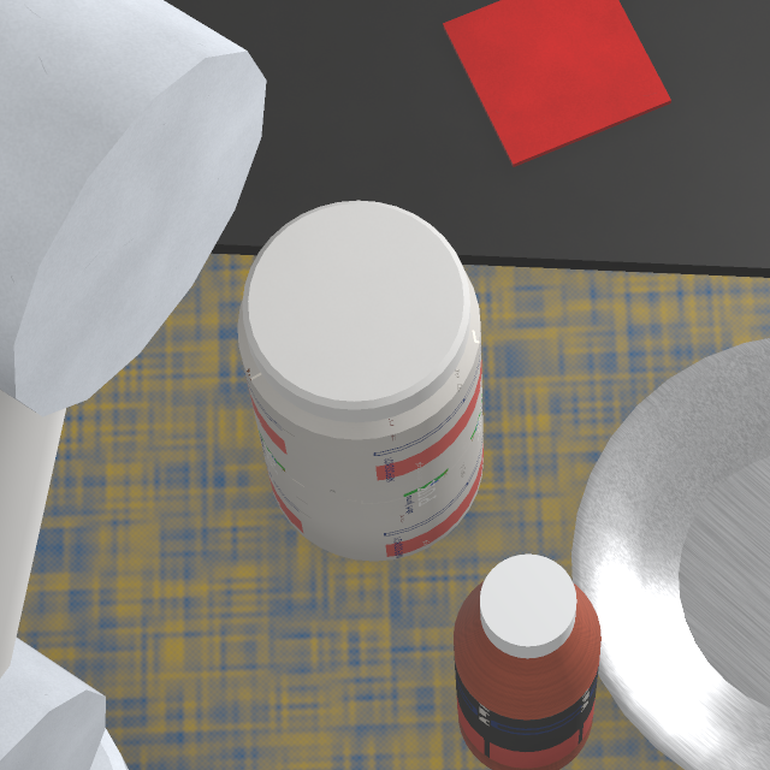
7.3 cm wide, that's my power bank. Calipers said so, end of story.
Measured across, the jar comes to 7.6 cm.
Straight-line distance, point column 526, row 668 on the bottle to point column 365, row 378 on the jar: 10.4 cm.
